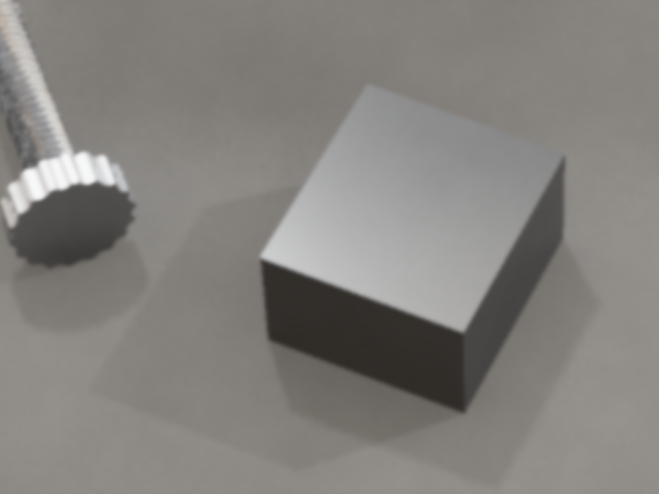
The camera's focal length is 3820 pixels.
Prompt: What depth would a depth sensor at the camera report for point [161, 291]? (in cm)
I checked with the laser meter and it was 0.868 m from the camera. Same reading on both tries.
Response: 86.8

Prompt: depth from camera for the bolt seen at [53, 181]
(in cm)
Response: 85.1

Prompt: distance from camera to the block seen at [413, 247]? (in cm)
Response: 83.4

